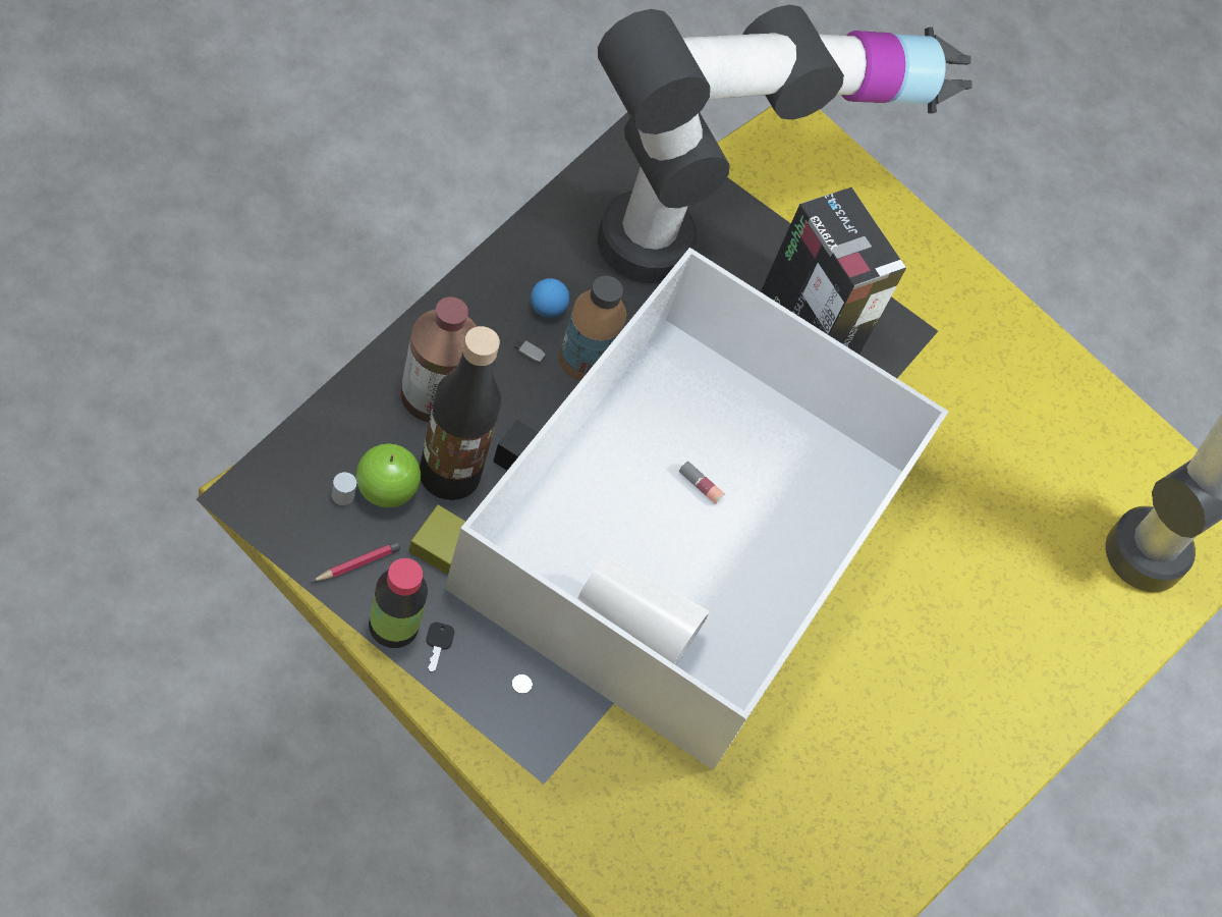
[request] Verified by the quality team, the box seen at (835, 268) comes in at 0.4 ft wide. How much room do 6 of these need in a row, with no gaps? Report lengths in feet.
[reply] 2.4 ft
